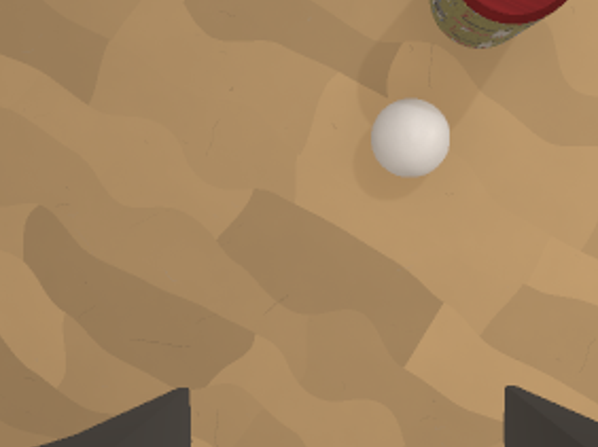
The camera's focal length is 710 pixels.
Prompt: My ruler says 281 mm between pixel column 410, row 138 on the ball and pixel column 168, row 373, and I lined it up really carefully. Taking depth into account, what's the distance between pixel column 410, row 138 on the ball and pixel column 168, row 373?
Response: 281 mm.

